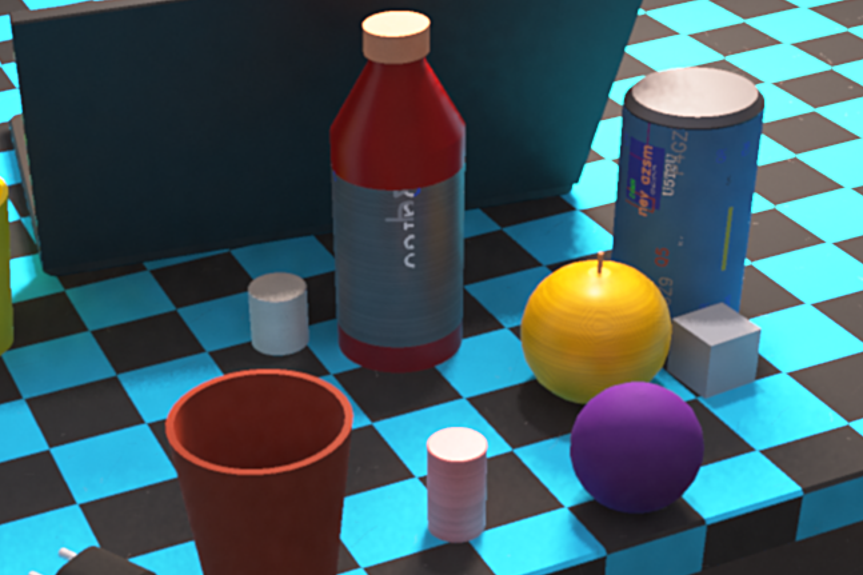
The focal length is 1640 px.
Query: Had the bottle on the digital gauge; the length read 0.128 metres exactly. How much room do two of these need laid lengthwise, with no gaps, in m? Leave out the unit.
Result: 0.256
